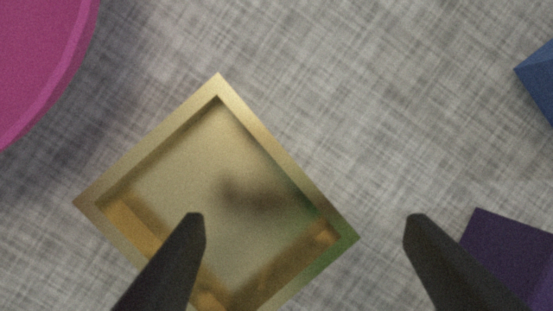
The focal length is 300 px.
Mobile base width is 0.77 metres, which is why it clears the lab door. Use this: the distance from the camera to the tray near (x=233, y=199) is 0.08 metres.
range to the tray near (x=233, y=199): 0.08 metres
